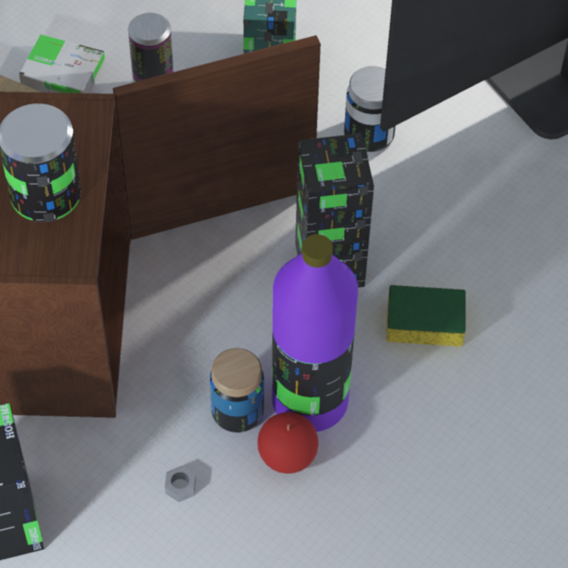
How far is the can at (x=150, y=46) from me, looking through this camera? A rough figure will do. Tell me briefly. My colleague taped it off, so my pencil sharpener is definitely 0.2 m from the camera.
About 2.1 m.
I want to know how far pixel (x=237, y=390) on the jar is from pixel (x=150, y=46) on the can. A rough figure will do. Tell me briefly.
Around 0.5 m.
